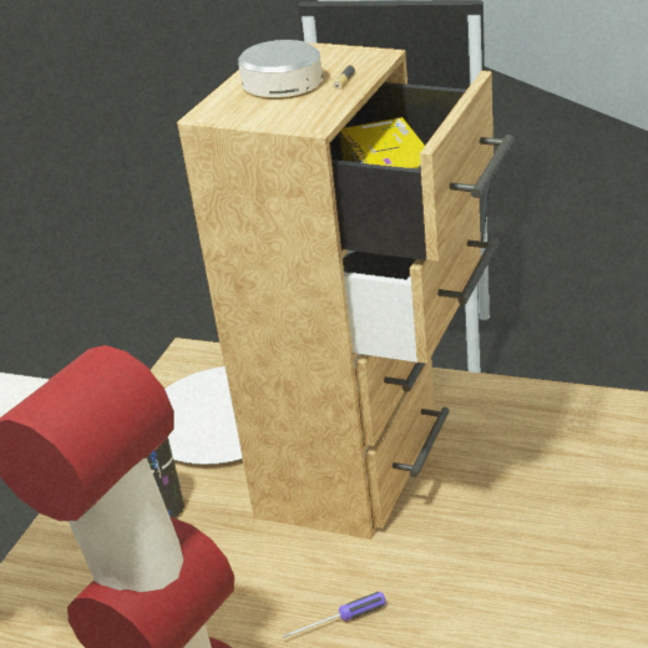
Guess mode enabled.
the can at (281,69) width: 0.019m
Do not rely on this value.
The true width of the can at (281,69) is 0.082m.
